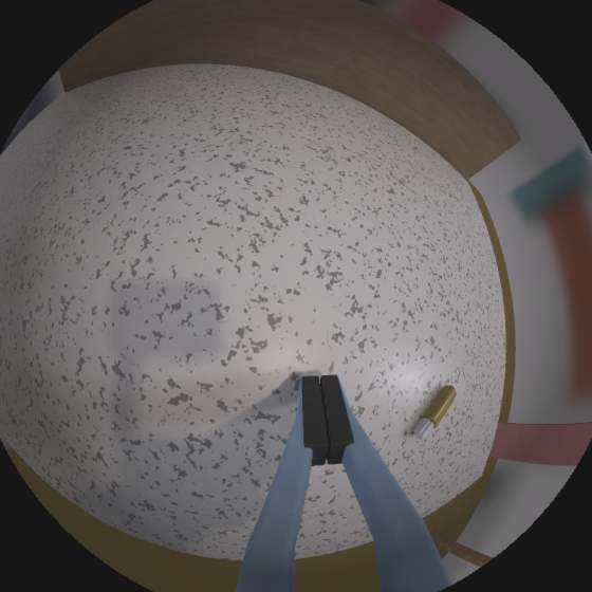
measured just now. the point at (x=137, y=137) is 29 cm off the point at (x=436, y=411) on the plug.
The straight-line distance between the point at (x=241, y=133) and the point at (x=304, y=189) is 7.2 cm.
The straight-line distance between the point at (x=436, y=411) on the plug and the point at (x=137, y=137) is 29 cm.
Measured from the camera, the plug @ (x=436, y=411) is 9.5 cm away.
